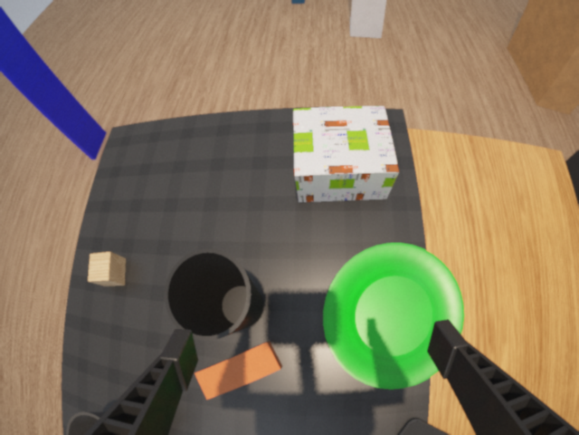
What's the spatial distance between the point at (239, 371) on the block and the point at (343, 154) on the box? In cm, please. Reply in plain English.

Roughly 22.7 cm in a straight line.

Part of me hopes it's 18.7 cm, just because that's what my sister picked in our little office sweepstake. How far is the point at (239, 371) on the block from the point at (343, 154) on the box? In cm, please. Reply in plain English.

I'd say 22.7 cm.

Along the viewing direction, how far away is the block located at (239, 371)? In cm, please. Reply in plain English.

Looks like 25.1 cm.

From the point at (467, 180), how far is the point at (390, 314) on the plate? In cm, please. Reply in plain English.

It's about 19.1 cm.

